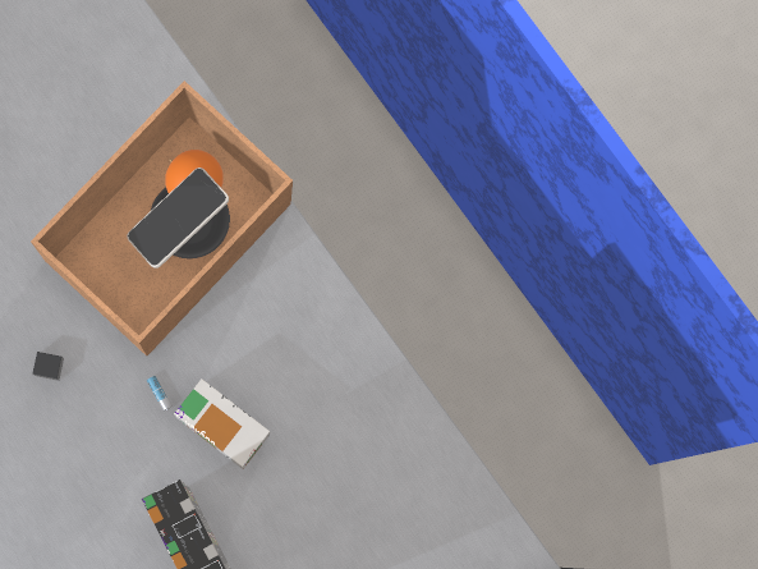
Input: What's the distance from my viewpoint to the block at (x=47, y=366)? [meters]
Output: About 2.57 m.
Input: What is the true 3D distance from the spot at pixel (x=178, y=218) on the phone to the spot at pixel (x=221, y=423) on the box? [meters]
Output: roughly 0.29 m
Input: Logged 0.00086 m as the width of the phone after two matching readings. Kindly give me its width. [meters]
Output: About 0.07 m, going by the photo. Is 0.00086 m a typo?
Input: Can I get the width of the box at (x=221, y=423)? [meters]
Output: I'd put it at 0.06 m.
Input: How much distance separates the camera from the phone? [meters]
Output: I'd say 2.49 m.
